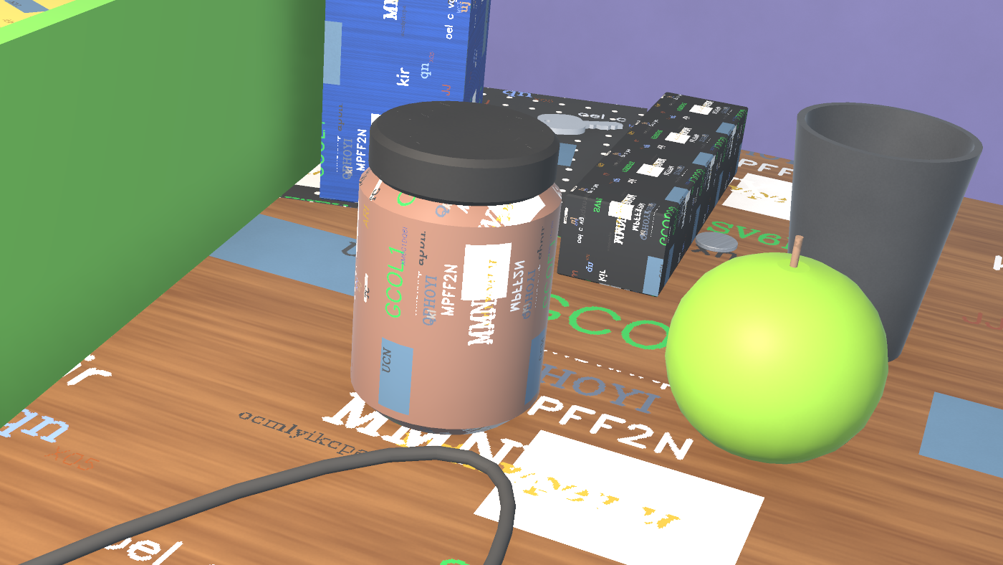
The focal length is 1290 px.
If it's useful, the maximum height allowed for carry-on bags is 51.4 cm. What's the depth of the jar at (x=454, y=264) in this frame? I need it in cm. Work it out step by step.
Real size ≈ 11.0 cm
Endpoints: (449, 433), (464, 102)
Apparent size = √((464 - 449)² + (433 - 102)²) = 331 px
Depth = focal length × real size / apparent size = 1290 × 11.0 / 331 = 42.9 cm
